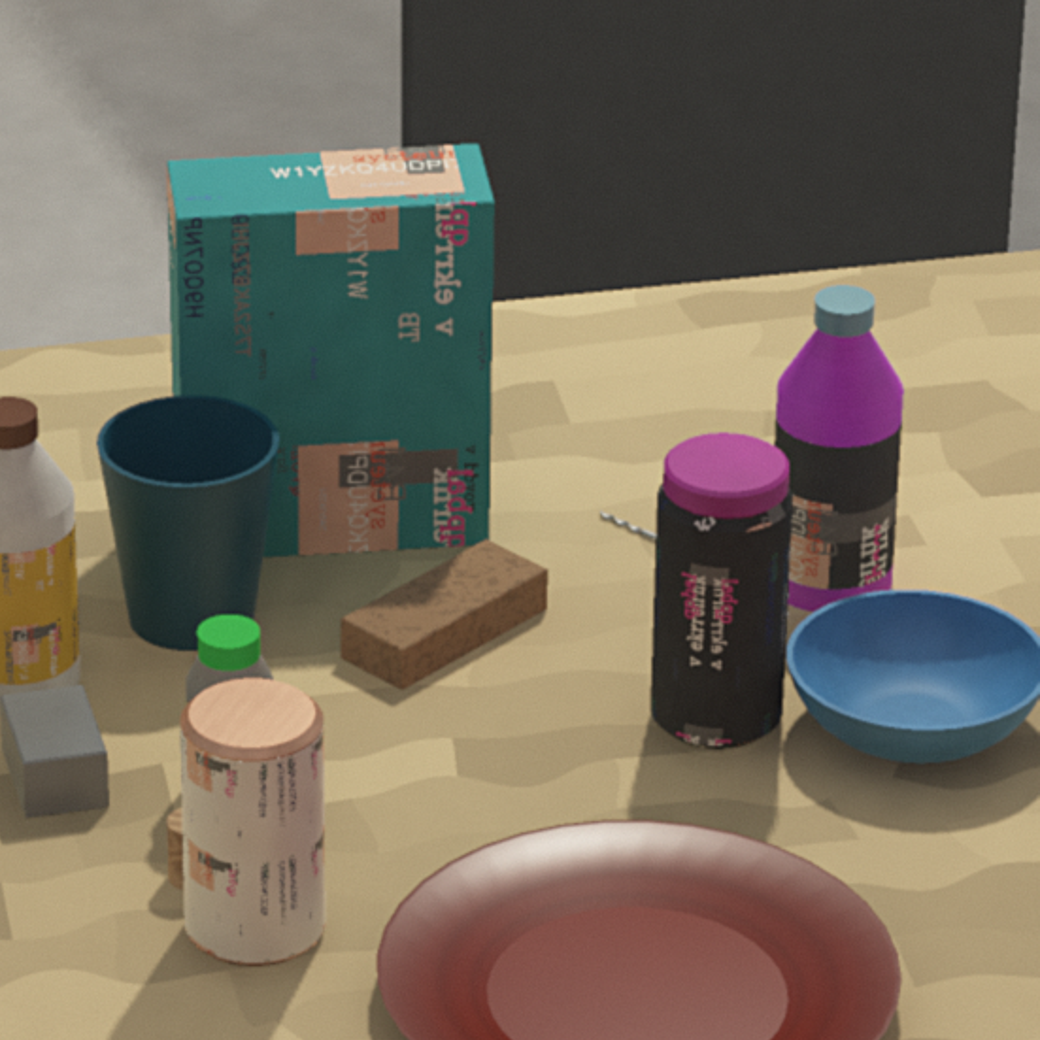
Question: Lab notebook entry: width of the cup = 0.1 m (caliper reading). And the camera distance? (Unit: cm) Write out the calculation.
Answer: Real span ≈ 10.0 cm (as stated)
Endpoints: (113, 536), (269, 507)
Apparent span = √((269 − 113)² + (536 − 507)²) = 159 px
Focal length ≈ 5480 px
Distance from the camera = focal length × real span / apparent span = 5480 × 10.0 / 159 = 344.7 cm
